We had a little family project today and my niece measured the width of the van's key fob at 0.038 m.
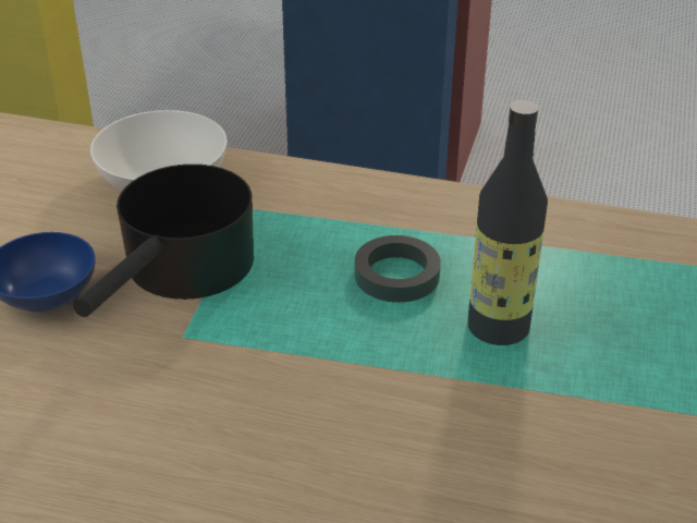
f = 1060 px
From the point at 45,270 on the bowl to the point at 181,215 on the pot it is 0.197 m.
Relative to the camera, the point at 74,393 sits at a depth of 1.197 m.
